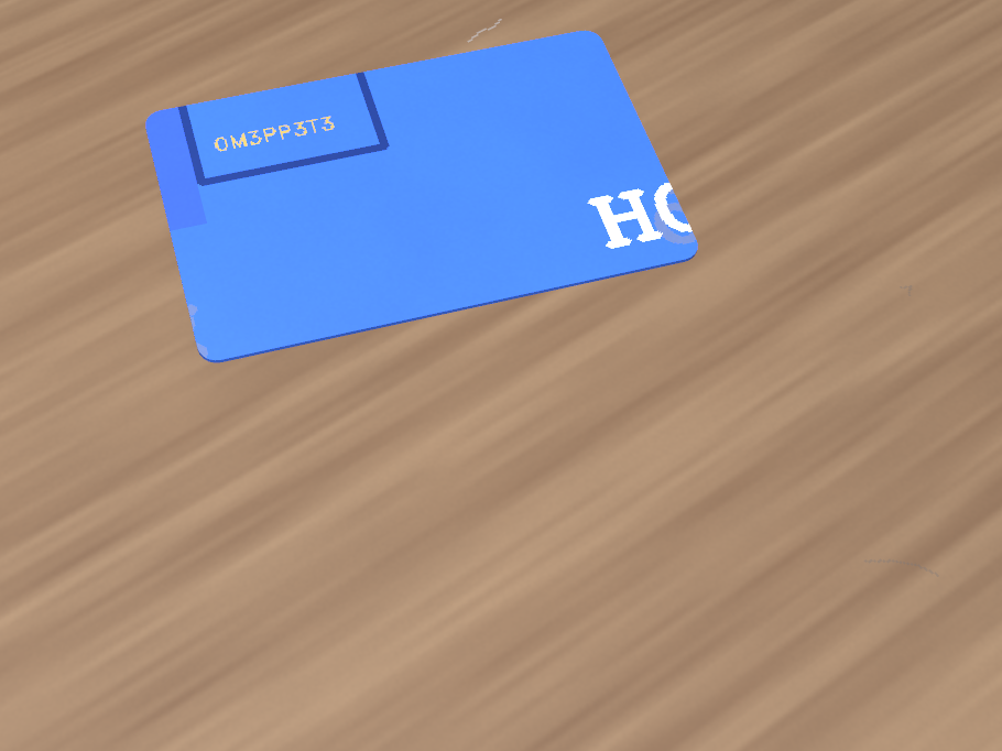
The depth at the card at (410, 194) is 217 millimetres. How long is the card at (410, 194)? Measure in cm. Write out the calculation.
Distance = 21.7 cm (your figure)
Opposite edges: (172, 240), (648, 137)
Size in pixels = sqrt((648 - 172)**2 + (240 - 137)**2) = 487 px
Focal length ~ 1560 px
Actual size = distance * size in pixels / focal length = 21.7 * 487 / 1560 = 6.8 cm
